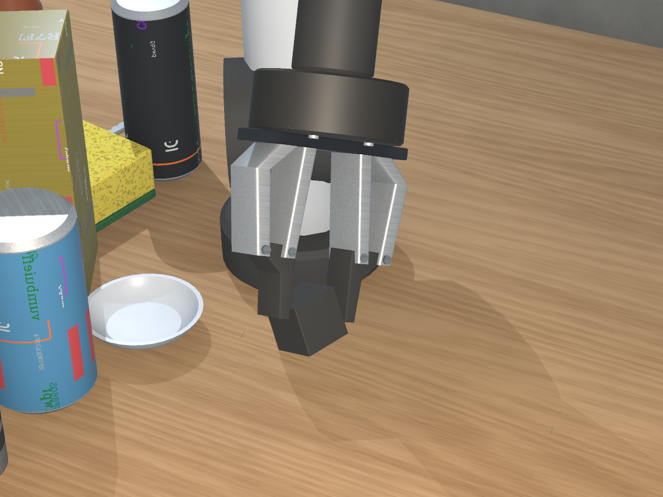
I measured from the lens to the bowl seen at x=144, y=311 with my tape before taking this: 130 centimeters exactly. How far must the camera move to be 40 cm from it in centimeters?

90

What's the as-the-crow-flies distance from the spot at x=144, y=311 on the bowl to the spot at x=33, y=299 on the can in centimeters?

15.5

